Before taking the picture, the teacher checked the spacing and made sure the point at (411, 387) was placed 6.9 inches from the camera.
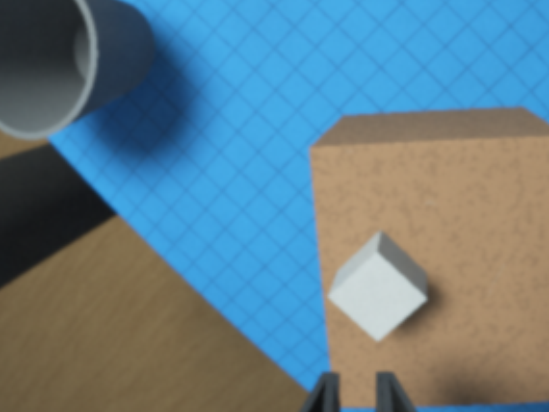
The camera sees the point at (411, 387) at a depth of 6.9 inches.
